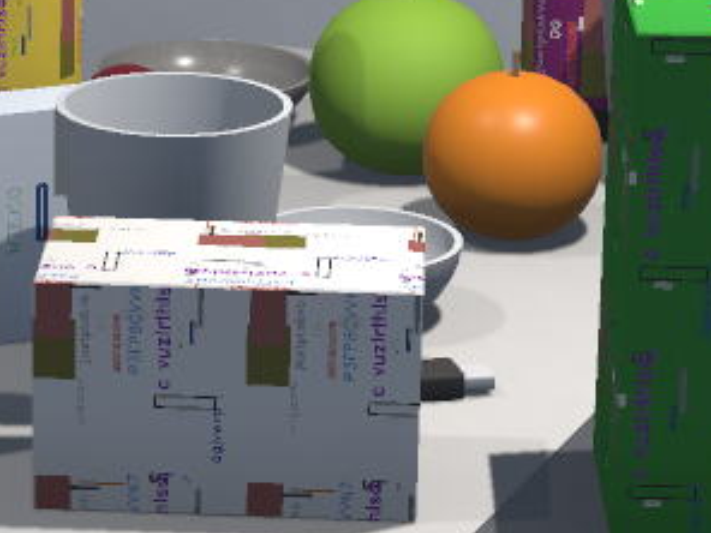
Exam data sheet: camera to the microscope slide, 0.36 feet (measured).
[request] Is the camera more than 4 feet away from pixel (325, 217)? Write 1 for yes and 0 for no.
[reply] 1
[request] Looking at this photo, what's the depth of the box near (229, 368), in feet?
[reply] Approximately 4 feet.
